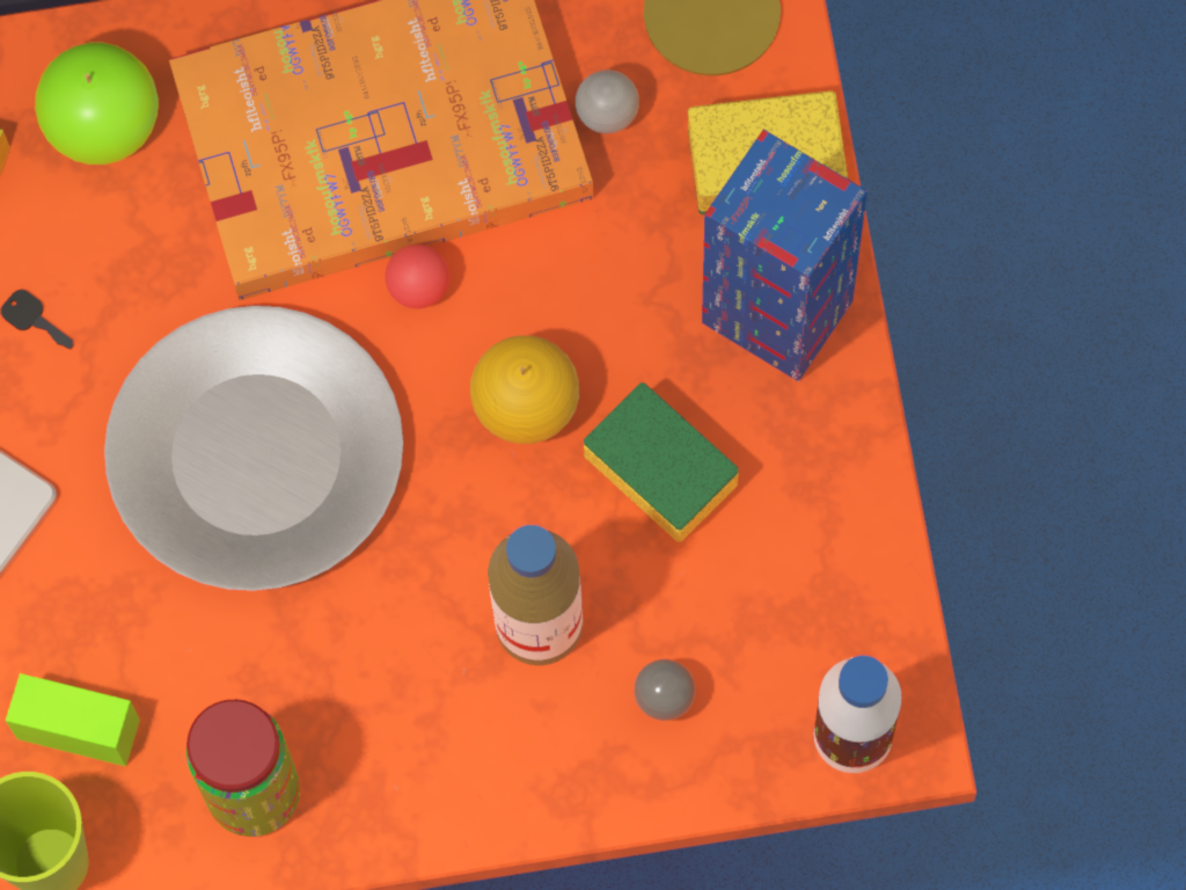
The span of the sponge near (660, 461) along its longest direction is 9 centimeters.
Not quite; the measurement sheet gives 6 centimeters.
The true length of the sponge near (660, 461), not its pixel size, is 6 centimeters.
